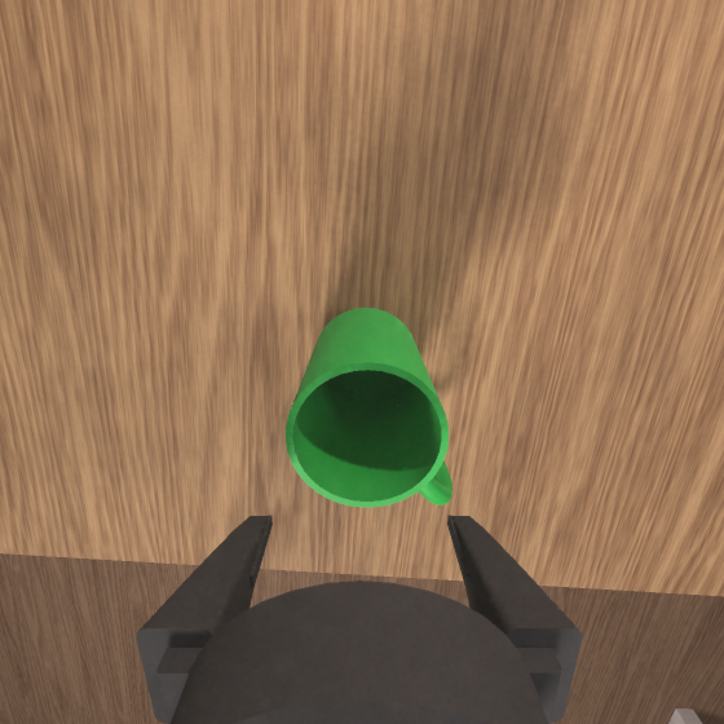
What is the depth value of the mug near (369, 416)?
0.25 m
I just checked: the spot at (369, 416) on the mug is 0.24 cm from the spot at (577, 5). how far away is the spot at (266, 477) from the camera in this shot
0.291 m
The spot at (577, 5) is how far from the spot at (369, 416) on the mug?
It looks closer to 0.237 m, so I'd double-check that 0.24 cm.
